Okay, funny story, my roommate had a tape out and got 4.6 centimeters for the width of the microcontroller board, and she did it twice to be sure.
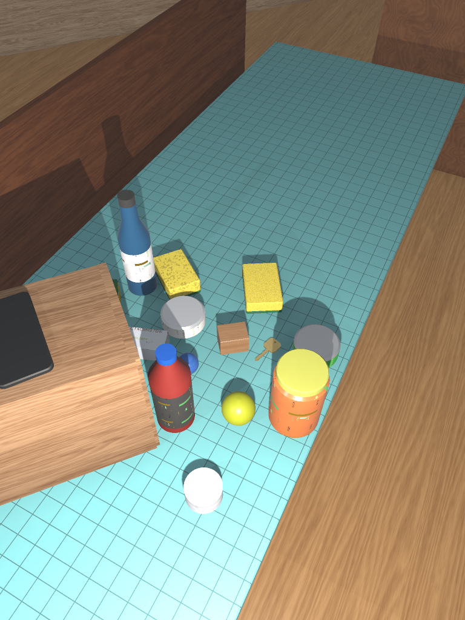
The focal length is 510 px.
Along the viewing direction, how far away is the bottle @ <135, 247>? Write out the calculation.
True size ≈ 5.7 cm
Endpoints: (119, 245), (149, 239)
Size in pixels = √((149 − 119)² + (245 − 239)²) = 31 px
Depth = focal length × true size / size in pixels = 510 × 5.7 / 31 = 93.8 cm
